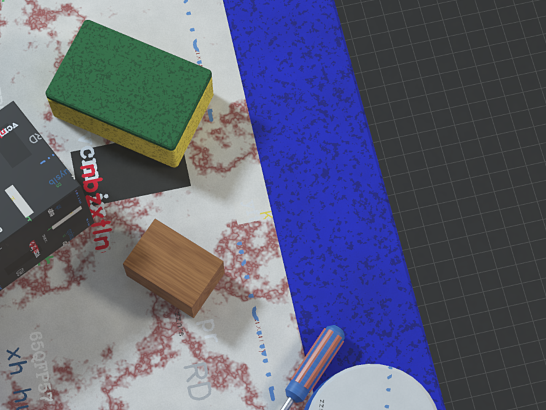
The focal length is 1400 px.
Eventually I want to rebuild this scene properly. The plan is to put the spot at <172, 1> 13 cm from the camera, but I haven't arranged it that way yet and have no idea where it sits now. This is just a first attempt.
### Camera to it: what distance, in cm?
96.6 cm.

